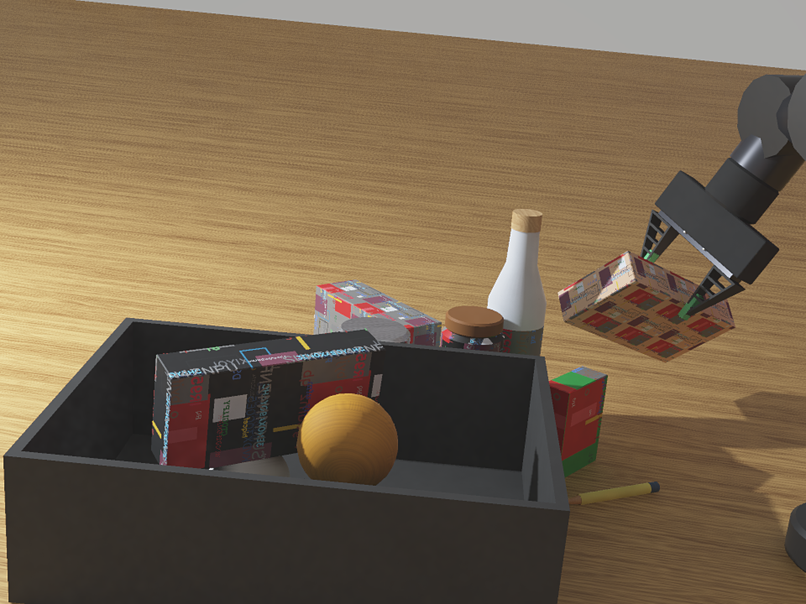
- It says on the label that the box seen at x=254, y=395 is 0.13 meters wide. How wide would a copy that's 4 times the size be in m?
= 0.52
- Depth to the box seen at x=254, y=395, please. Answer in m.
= 1.2
